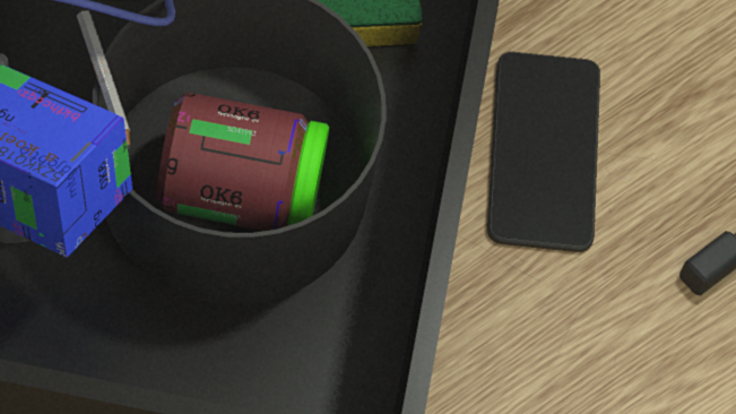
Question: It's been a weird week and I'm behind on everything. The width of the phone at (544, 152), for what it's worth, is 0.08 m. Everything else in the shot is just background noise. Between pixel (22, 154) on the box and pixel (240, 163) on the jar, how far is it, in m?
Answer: 0.19 m

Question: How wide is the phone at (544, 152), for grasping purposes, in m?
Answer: 0.08 m

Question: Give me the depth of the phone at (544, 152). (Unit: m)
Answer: 1.71 m

